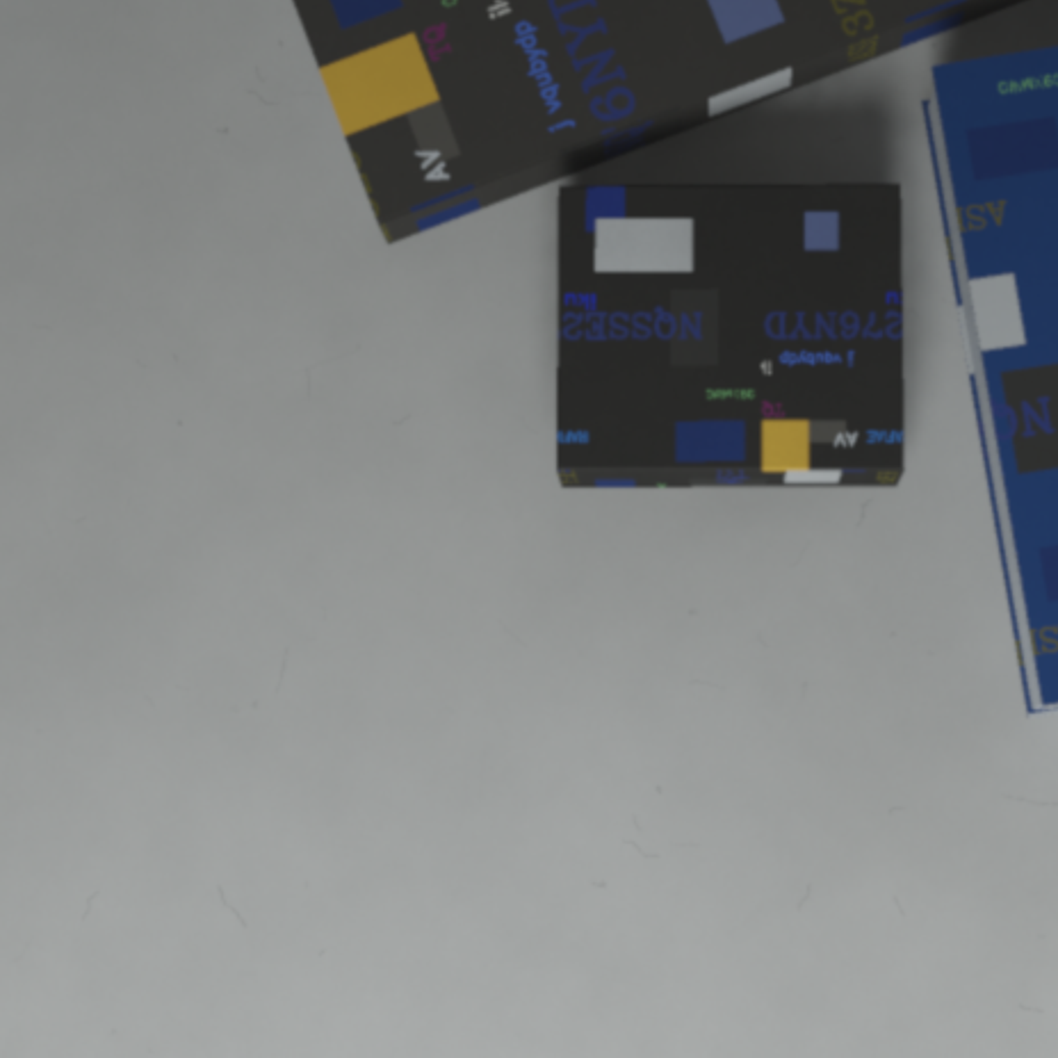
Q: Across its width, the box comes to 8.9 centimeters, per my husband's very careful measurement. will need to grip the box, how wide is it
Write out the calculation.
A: Real size ≈ 8.9 cm (given)
Answer: 8.9 cm
